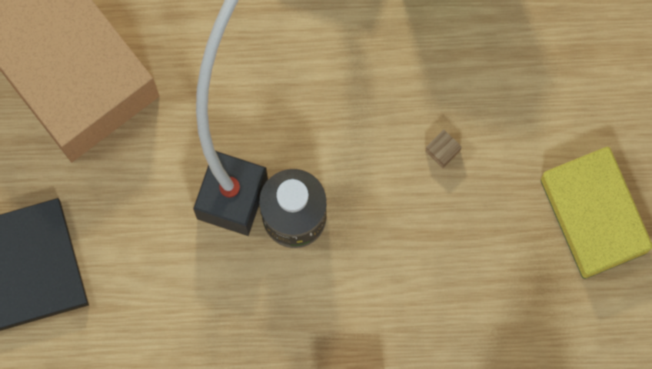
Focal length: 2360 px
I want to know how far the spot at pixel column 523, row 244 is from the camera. Depth: 2.43 meters.
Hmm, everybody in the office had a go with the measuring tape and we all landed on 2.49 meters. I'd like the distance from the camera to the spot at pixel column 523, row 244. No need to estimate: it's 2.49 meters.
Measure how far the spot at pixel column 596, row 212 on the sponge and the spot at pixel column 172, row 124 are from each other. 0.46 meters
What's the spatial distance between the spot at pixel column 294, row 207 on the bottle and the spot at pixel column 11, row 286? 0.33 meters
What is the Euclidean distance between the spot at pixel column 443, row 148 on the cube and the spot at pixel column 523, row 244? I get 0.13 meters.
